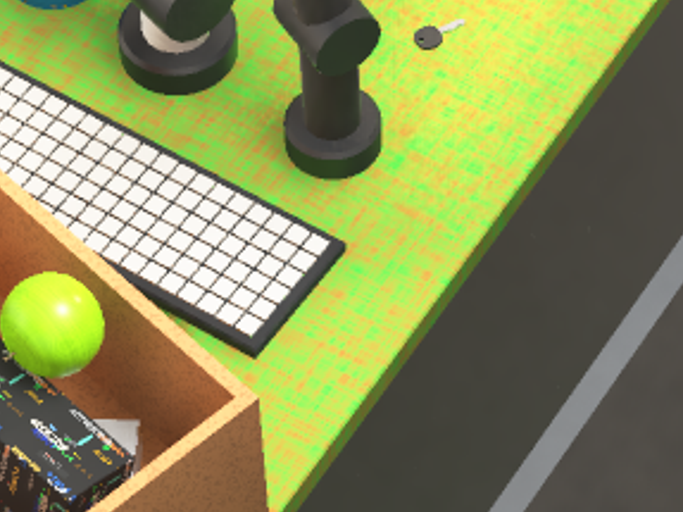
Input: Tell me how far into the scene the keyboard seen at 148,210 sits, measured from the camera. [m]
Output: Its depth is about 3.72 m.
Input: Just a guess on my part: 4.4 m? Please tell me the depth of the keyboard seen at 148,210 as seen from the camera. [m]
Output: Roughly 3.72 m.
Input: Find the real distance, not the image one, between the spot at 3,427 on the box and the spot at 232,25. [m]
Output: Straight line: 0.51 m.
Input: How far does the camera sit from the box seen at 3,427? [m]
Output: It's about 3.45 m away.
